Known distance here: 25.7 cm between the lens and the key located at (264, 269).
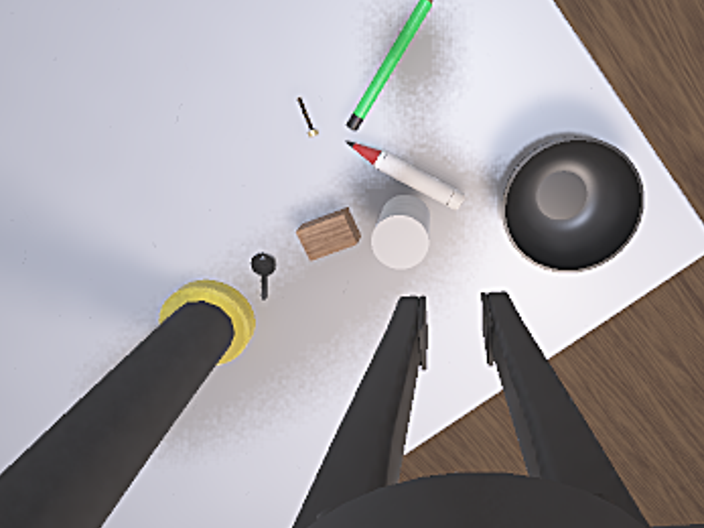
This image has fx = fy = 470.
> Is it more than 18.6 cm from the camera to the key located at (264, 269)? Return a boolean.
True
